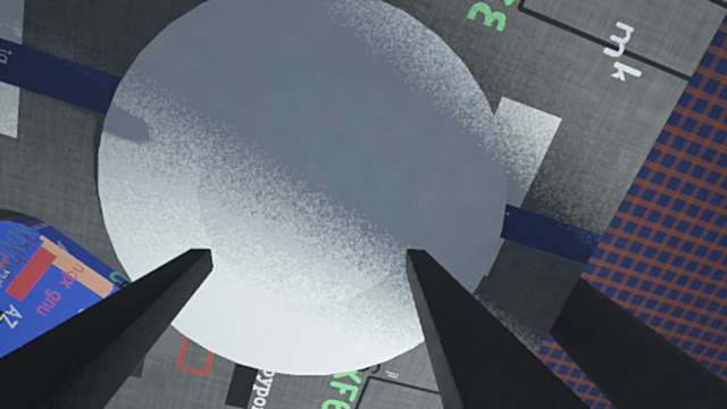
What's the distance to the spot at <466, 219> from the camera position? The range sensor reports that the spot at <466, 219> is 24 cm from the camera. 24 cm
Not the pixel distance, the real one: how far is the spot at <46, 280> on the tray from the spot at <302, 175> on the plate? 21.1 cm
